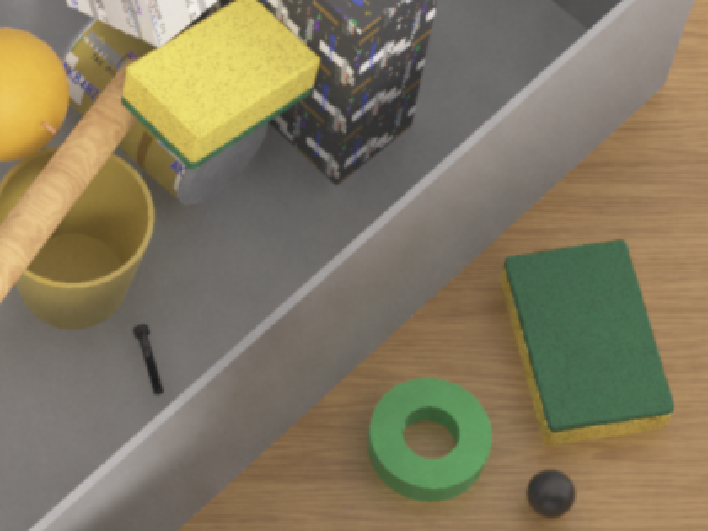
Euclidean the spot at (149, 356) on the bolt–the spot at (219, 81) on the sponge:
17 centimeters
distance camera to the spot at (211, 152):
153 centimeters
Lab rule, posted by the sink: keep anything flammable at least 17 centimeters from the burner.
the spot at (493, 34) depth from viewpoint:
171 centimeters
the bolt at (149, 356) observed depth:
158 centimeters
